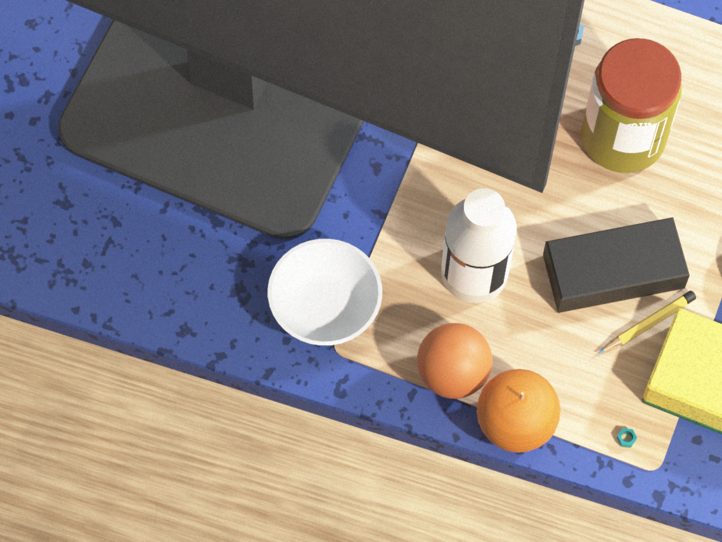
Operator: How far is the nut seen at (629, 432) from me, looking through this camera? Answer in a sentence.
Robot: The depth is 177 centimetres.
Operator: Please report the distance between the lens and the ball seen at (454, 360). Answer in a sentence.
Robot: It's roughly 173 centimetres from the lens.
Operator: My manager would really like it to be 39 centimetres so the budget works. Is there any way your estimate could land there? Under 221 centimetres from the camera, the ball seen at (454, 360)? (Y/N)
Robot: Y.
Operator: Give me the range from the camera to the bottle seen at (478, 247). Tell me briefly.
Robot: Estimated at 172 centimetres.
